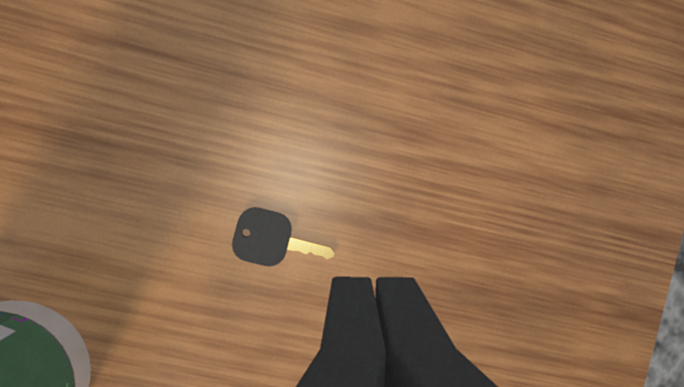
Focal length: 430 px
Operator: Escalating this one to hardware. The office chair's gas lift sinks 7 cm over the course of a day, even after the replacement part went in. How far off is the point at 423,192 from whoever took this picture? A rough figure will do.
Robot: ~22 cm.
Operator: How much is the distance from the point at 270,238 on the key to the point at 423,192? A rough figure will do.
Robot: ~8 cm.
